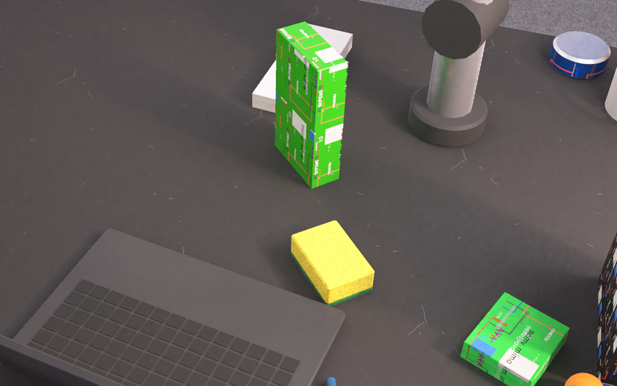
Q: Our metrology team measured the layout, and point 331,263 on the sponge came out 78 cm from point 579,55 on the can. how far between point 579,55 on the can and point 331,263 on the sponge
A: 78 cm
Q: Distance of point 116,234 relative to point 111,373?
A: 26.9 cm
